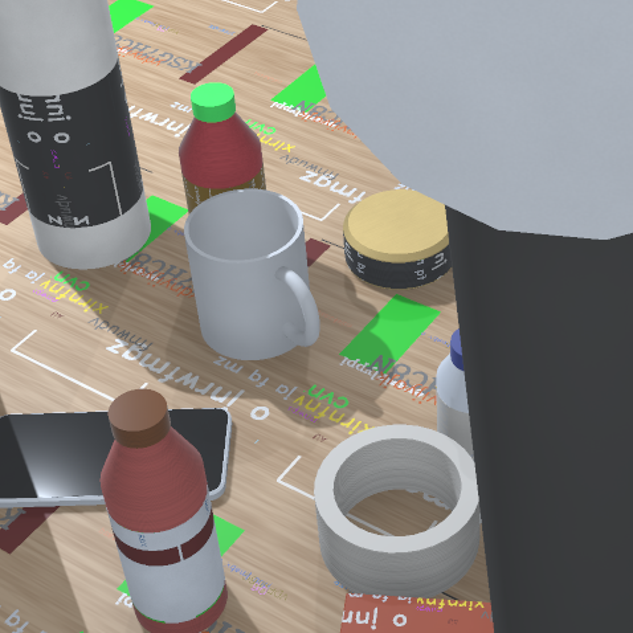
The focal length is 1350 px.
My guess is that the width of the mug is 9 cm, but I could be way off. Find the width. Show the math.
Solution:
Depth ≈ 92.3 cm
Endpoints: (194, 284), (306, 265)
Size in pixels = √((306 - 194)² + (284 - 265)²) = 114 px
Actual size = depth × size in pixels / focal length = 92.3 × 114 / 1350 = 7.8 cm
